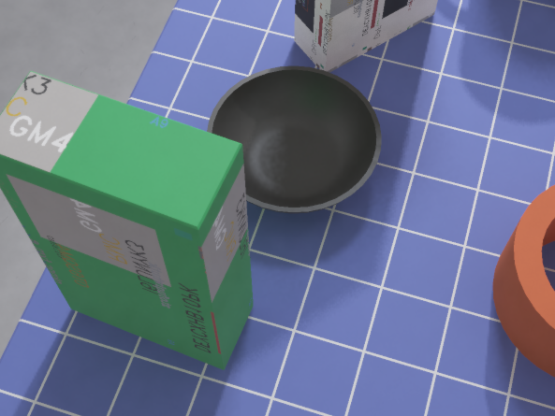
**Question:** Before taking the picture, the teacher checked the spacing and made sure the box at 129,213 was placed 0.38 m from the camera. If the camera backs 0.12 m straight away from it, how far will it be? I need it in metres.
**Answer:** 0.5 m.

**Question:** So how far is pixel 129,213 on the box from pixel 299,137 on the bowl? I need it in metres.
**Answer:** 0.26 m.

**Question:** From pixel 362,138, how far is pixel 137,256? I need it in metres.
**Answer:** 0.24 m.

